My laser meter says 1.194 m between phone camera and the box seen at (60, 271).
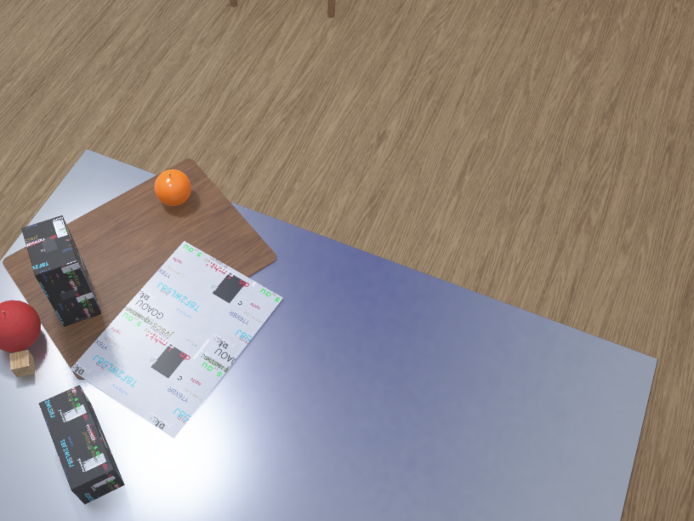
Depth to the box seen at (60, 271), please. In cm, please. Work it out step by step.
Distance ≈ 119.4 cm, as given
Answer: 119.4 cm
